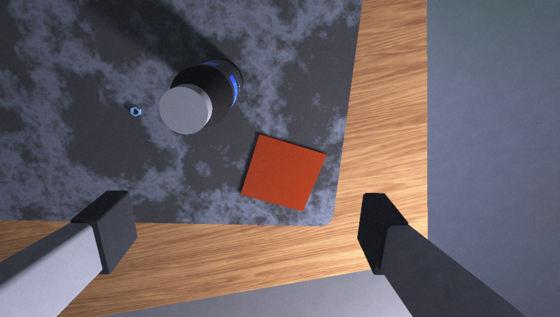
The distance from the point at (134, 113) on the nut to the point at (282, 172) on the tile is 7.2 inches.
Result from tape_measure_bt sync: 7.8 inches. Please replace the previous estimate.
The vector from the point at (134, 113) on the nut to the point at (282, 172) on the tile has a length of 7.8 inches.
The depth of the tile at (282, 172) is 14.7 inches.
